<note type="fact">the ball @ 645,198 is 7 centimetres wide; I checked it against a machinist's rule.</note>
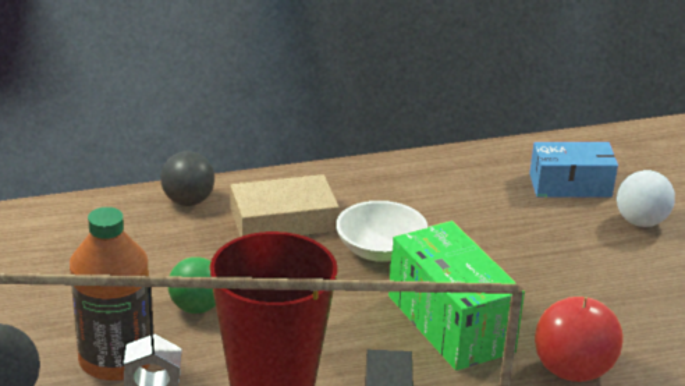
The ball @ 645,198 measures 7 centimetres across.
